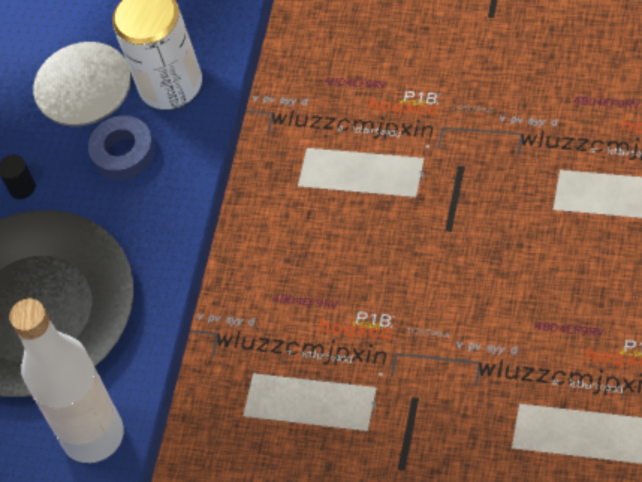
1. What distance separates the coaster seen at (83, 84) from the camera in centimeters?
232
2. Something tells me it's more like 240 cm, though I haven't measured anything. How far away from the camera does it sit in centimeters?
232
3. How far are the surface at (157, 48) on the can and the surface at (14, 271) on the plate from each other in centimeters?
26
